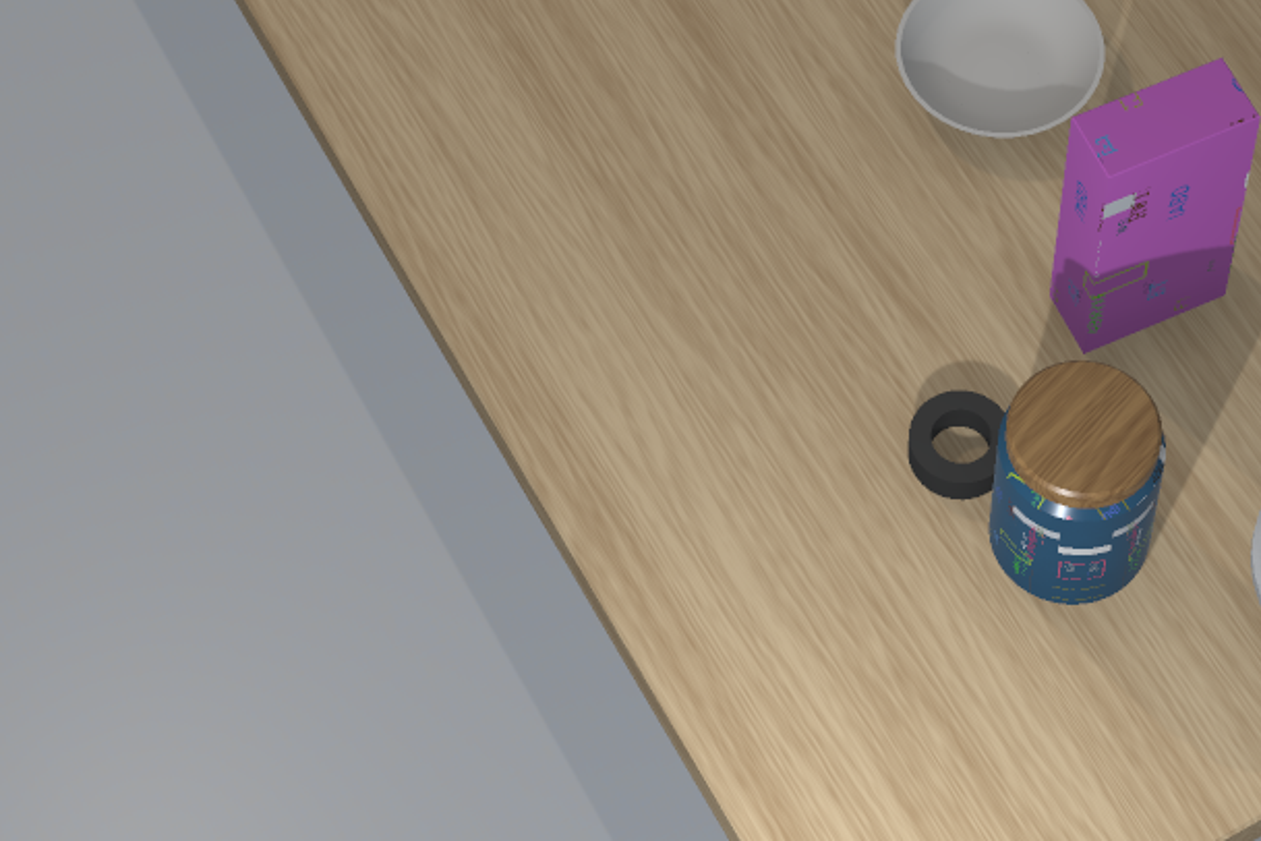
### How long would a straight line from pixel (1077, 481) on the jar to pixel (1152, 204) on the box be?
~0.16 meters.

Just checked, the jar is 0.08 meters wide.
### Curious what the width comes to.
0.08 meters.

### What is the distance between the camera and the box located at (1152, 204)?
~1.85 meters.

